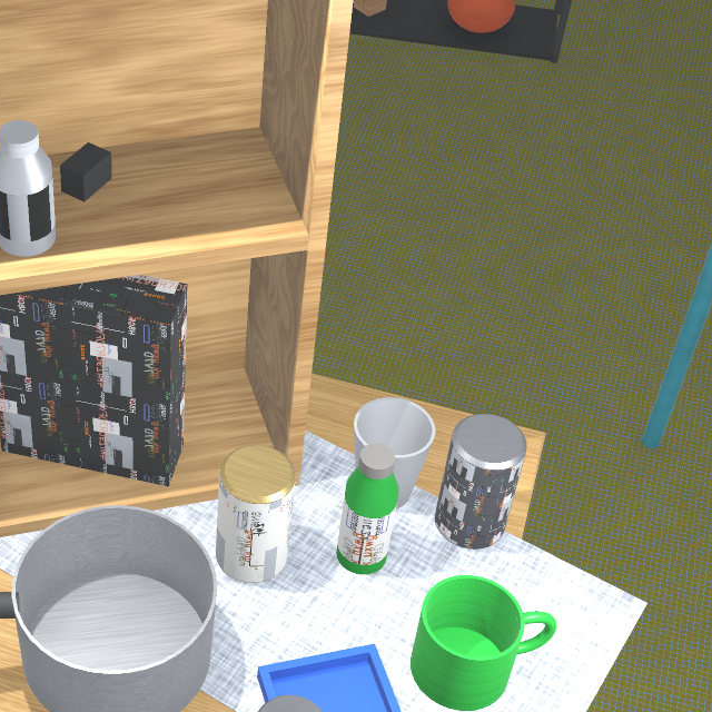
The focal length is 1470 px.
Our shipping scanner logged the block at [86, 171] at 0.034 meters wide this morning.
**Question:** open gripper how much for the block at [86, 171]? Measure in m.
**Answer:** Measured across, the block at [86, 171] comes to 0.034 meters.

